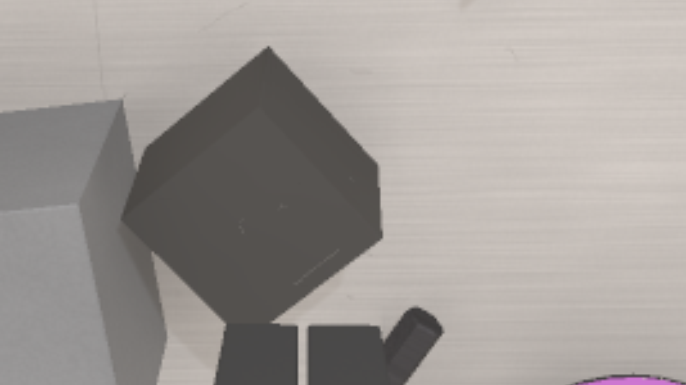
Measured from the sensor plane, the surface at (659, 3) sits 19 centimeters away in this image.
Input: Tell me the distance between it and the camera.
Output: 19 centimeters.
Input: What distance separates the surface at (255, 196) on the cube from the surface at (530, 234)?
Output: Roughly 4.9 centimeters.
